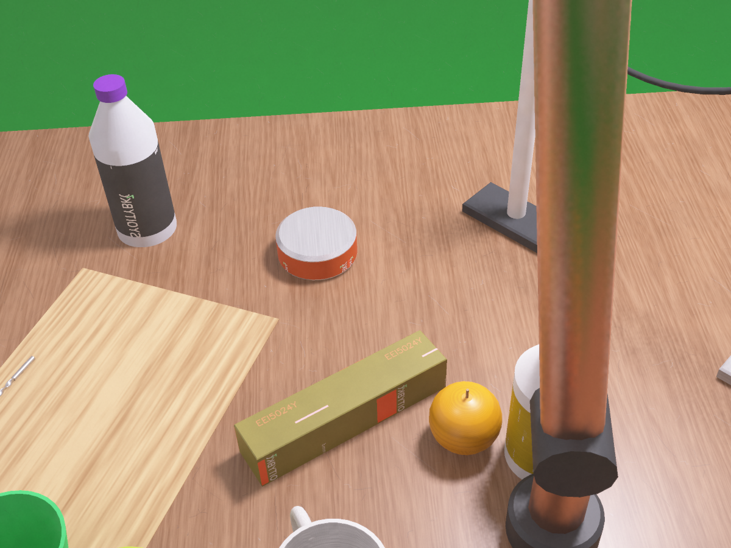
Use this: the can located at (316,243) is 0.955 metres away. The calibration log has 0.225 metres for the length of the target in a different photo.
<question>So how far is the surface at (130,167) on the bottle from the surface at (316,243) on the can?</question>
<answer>0.202 metres.</answer>
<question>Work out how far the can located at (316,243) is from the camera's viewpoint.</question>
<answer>0.955 metres.</answer>
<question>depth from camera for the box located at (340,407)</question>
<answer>0.797 metres.</answer>
